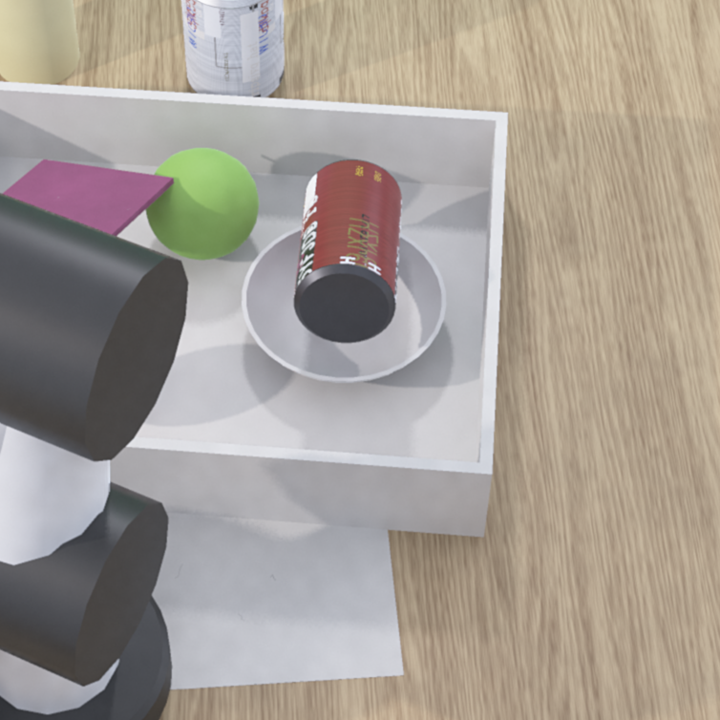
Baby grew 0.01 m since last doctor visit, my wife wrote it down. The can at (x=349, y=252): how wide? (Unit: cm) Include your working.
Depth: about 133.8 cm
Edge pixels: (299, 248), (398, 254)
Apparent size = sqrt((398 - 299)^2 + (254 - 248)^2) = 99 px
Focal length: about 2060 px
True size = depth * apparent size / focal length = 133.8 * 99 / 2060 = 6.4 cm
